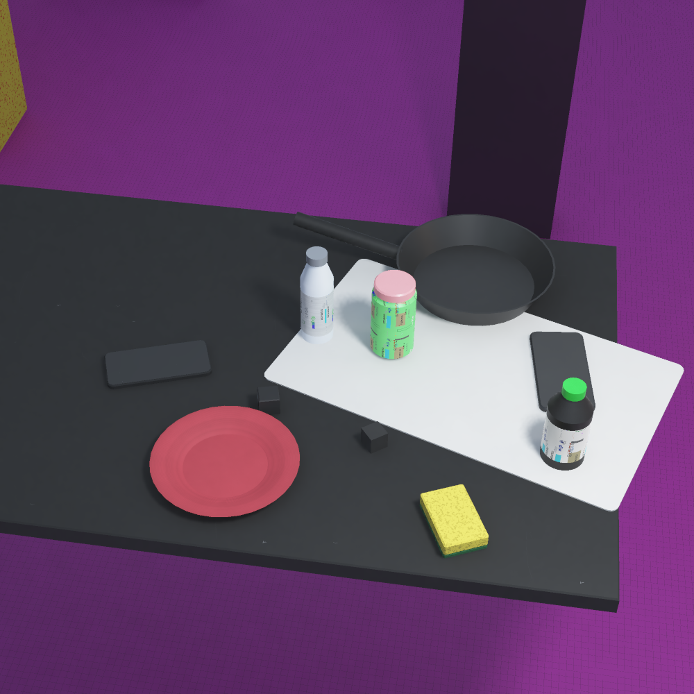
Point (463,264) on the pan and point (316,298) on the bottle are 0.3m apart.
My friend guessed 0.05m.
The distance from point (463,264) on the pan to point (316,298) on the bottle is 0.3m.
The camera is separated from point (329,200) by 3.46m.
